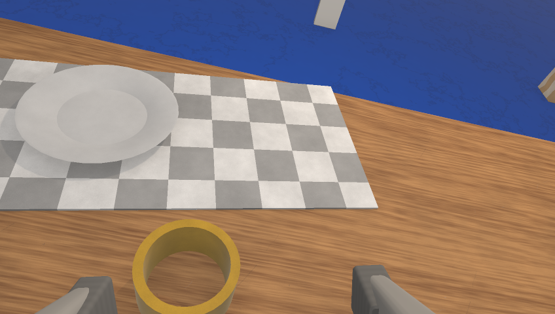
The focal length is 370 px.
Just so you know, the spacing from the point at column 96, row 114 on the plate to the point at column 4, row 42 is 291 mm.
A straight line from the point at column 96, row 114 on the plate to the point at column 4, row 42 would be 291 mm long.
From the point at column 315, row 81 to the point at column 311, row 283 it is 2061 mm.
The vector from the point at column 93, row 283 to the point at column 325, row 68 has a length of 2584 mm.
